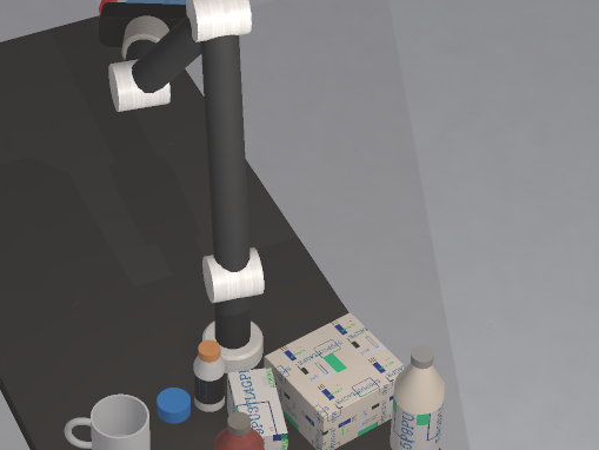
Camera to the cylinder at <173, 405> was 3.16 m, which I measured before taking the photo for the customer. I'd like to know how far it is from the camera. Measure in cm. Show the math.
Depth = 316.0 cm (given)
So the depth is 316.0 cm.
